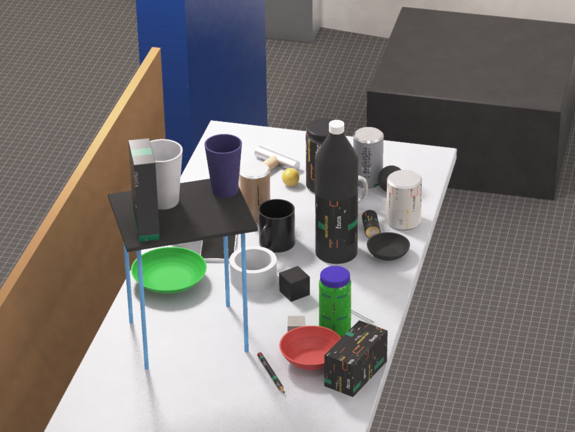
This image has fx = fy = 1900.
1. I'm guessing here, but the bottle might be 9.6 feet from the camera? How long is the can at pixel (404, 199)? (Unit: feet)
0.4 feet
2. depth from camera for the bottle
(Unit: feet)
12.6 feet
